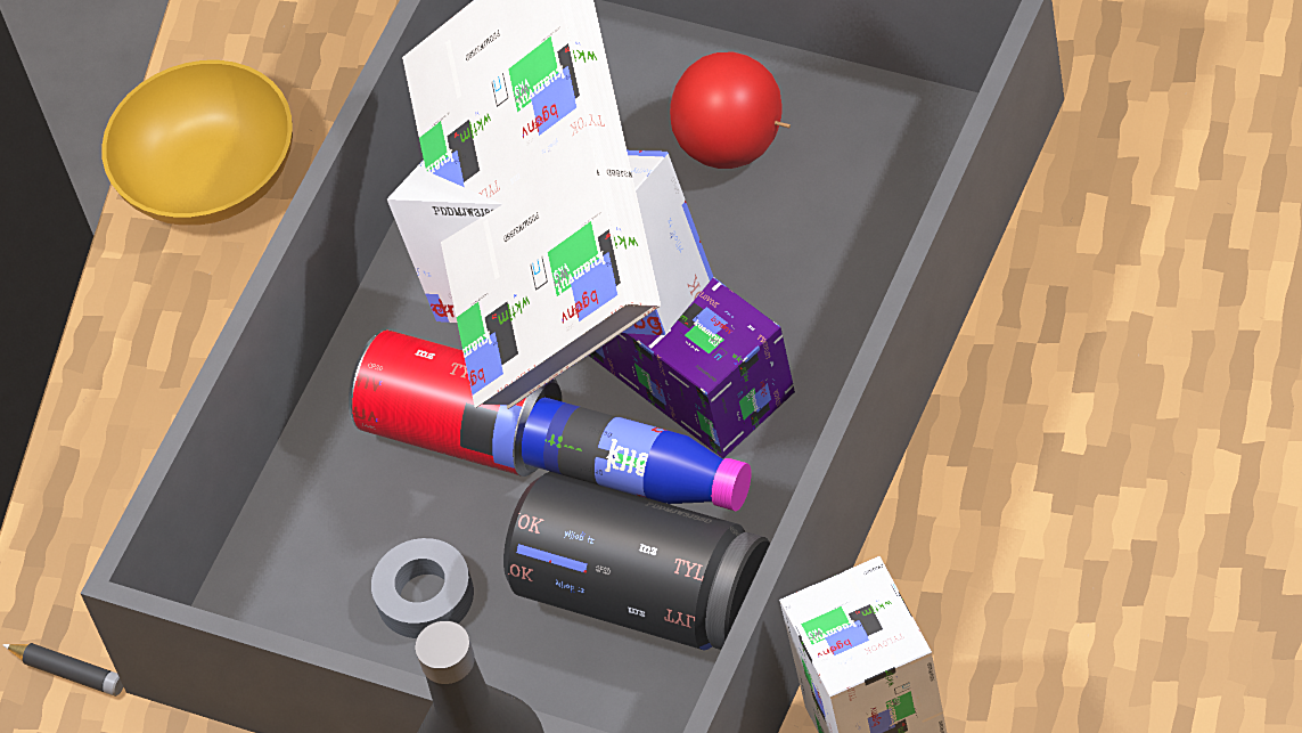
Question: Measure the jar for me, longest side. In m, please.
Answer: 0.15

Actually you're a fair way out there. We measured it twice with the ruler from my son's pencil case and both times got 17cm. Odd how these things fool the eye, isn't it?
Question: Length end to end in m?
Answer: 0.17

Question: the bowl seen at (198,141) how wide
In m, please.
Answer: 0.14

